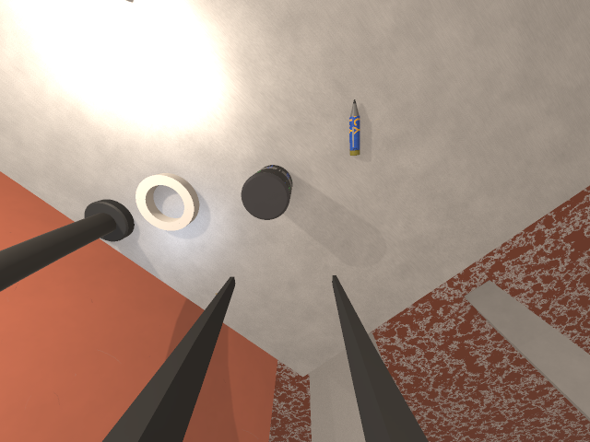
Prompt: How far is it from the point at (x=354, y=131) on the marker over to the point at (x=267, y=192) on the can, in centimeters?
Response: Around 18.9 cm.

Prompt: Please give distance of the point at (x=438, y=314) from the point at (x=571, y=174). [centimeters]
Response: Around 129.2 cm.

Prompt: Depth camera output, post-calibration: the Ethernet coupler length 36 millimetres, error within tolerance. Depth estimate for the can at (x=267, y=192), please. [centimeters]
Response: Around 31.6 cm.

